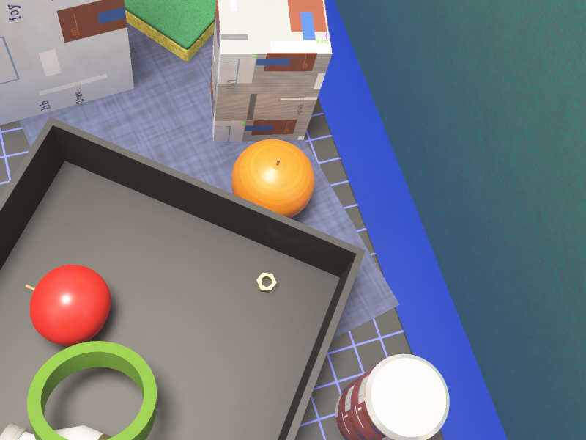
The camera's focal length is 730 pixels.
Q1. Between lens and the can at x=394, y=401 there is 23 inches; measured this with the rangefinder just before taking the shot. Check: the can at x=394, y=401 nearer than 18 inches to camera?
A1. Nope

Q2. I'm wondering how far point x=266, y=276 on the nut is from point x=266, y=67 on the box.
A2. 8 inches

